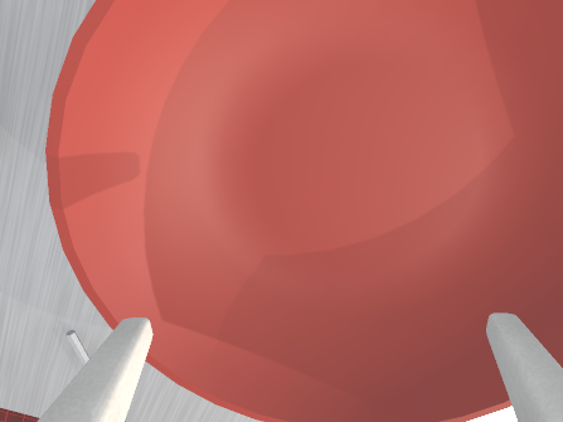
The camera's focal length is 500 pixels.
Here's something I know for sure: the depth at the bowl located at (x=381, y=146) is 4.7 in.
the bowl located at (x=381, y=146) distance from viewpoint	4.7 in.
